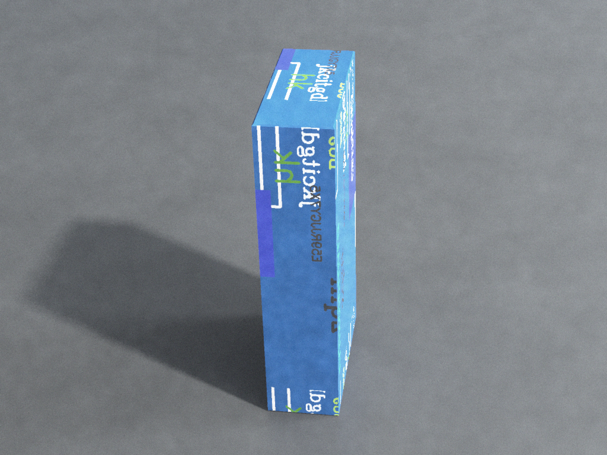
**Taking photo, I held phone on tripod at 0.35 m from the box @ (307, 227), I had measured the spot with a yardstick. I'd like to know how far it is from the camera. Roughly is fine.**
0.35 m

